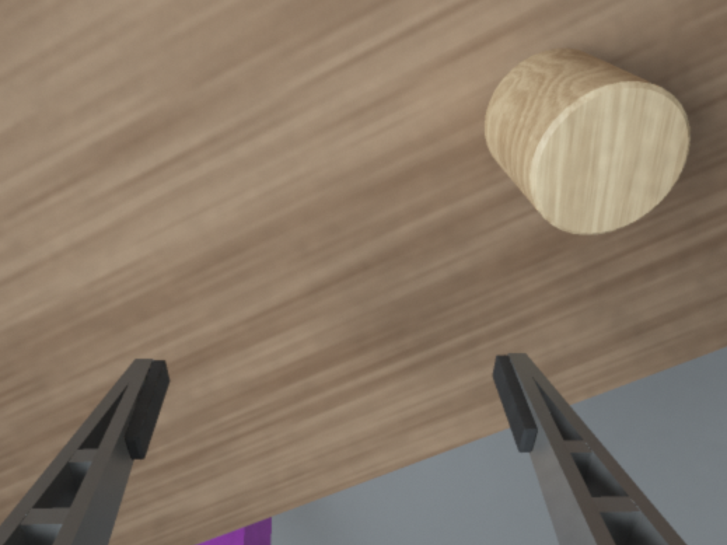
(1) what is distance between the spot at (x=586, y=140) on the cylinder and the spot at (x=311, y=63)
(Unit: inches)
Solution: The distance is about 2.7 inches.
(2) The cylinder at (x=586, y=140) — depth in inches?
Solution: The cylinder at (x=586, y=140) sits about 4.8 inches away.
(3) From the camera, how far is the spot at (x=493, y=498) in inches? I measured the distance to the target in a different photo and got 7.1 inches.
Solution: 66.5 inches, roughly.
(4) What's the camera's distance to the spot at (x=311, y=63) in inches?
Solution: It's 5.6 inches away.
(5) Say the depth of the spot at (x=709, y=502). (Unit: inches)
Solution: Around 71.4 inches.
